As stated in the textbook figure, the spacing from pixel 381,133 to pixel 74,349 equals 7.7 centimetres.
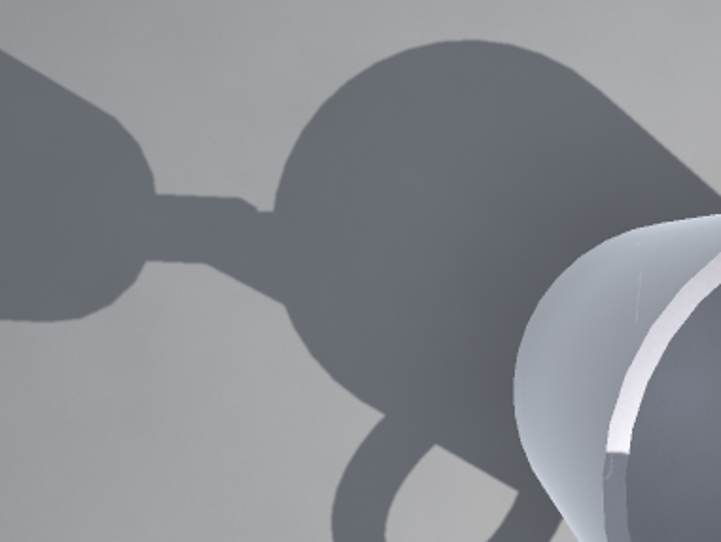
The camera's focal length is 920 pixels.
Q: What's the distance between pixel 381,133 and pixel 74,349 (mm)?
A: 77 millimeters
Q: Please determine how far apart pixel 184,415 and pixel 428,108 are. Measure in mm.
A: 80 millimeters
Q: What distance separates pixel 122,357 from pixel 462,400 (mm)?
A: 70 millimeters
